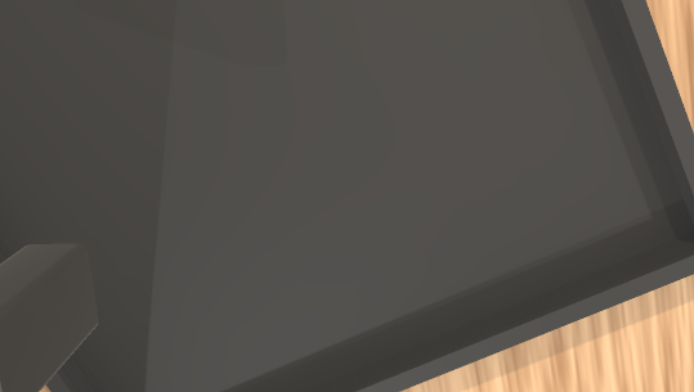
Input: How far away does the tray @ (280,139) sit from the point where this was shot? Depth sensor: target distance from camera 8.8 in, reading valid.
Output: 8.8 in
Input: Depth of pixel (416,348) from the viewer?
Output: approximately 9.4 in
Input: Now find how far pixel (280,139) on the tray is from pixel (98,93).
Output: approximately 2.1 in
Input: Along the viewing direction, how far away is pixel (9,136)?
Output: approximately 9.1 in
